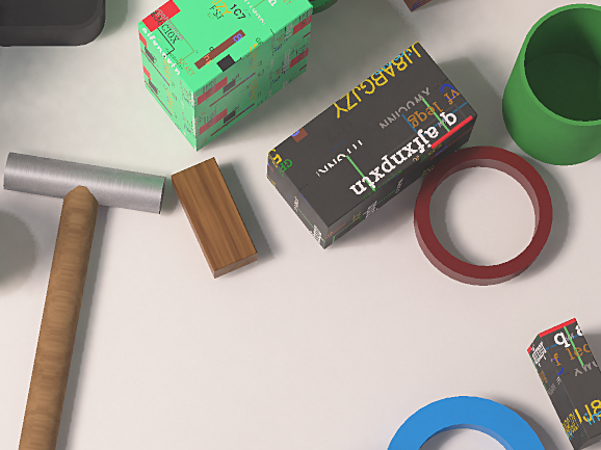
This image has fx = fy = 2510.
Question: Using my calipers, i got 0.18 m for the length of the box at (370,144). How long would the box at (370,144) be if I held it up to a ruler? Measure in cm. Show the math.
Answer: Physical size = 18.0 cm (your figure)
There's nothing to calculate: the length is 18.0 cm.
